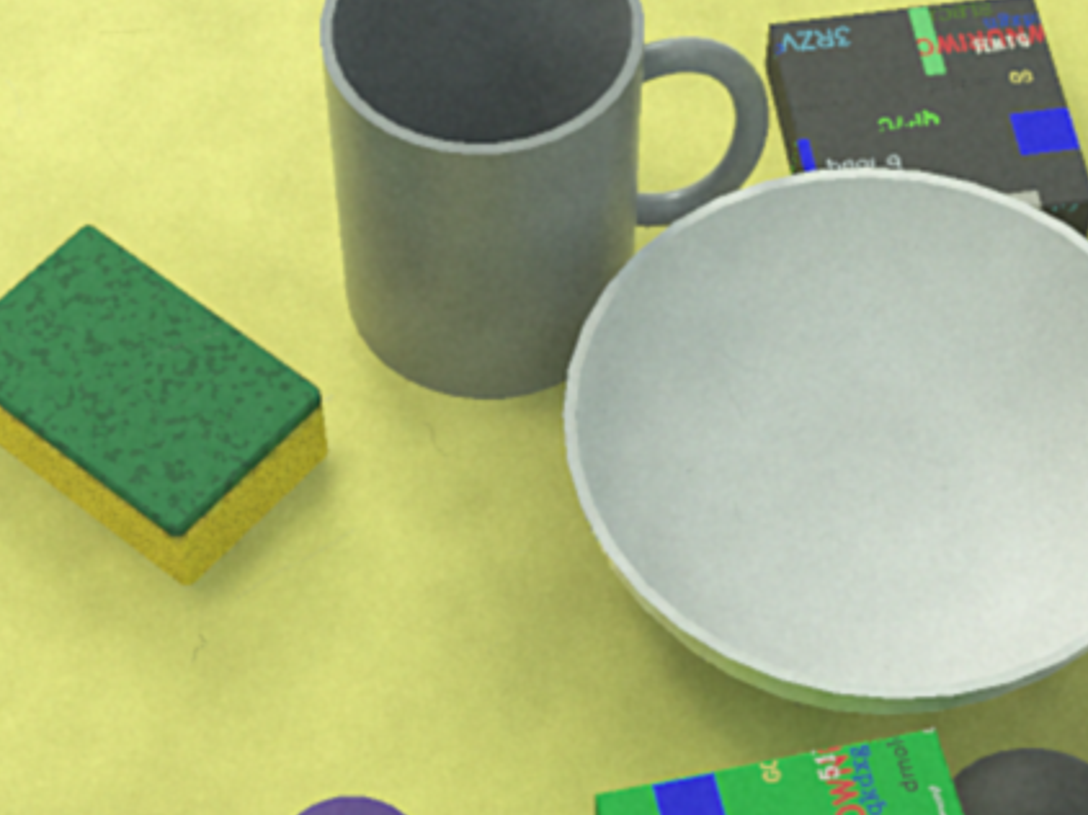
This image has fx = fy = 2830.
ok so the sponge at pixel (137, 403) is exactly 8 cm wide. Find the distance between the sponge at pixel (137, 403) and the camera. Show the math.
Actual span ≈ 8.0 cm (as stated)
Endpoints: (63, 494), (206, 308)
Span in pixels = √((206 − 63)² + (494 − 308)²) = 235 px
Depth = focal length × actual span / span in pixels = 2830 × 8.0 / 235 = 96.3 cm
